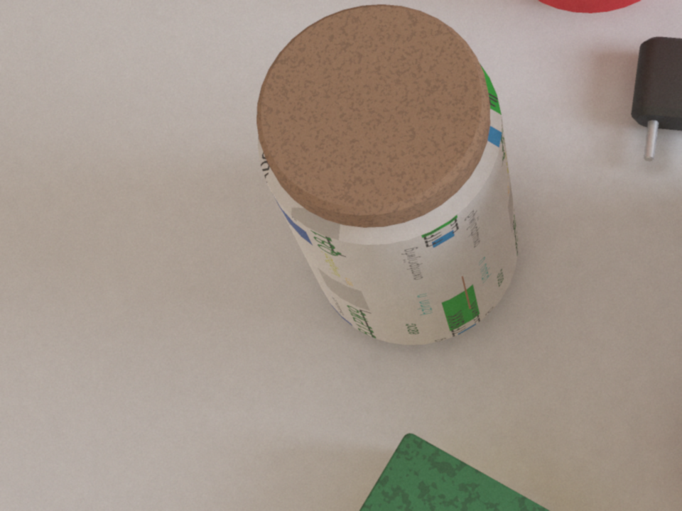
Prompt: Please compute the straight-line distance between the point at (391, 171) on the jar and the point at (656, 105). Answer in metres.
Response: around 0.173 metres

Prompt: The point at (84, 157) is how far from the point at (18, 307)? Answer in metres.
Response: around 0.075 metres

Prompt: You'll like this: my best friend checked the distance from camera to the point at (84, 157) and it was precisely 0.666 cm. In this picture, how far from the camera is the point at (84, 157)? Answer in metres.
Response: That 0.666 cm doesn't fit this picture. I'd estimate 0.666 metres.

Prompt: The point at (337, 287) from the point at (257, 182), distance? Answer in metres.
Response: around 0.104 metres

